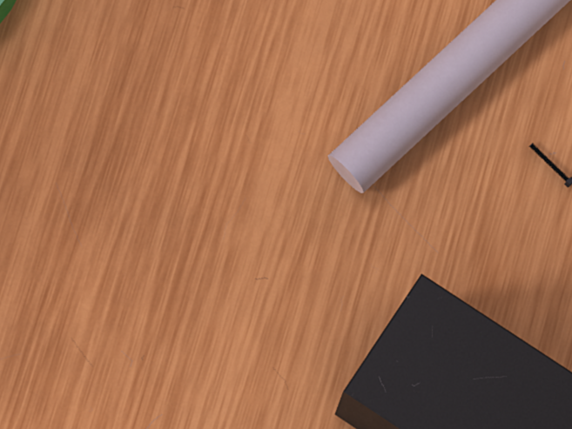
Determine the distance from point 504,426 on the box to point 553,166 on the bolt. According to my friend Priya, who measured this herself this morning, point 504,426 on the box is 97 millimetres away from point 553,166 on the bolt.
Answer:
97 millimetres.
